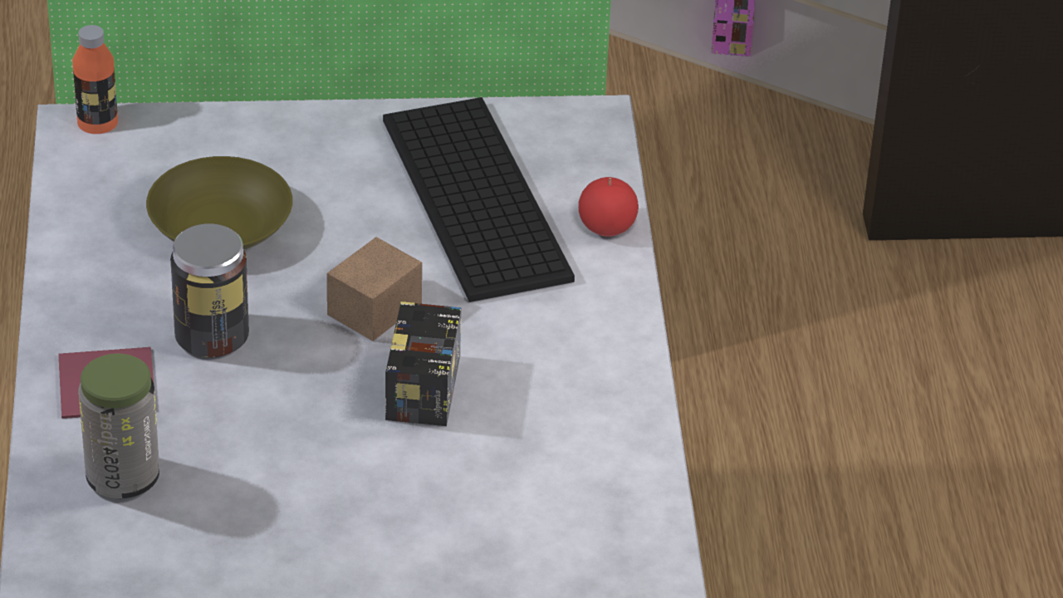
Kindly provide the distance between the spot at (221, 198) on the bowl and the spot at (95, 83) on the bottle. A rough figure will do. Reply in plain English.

A string stretched from the spot at (221, 198) on the bowl to the spot at (95, 83) on the bottle would measure 0.2 meters.

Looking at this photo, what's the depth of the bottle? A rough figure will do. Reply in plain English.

The scene depth at the bottle is 3.8 meters.

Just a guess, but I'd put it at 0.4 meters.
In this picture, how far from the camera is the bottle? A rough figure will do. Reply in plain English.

In camera coordinates, the bottle has a depth of 3.8 meters.

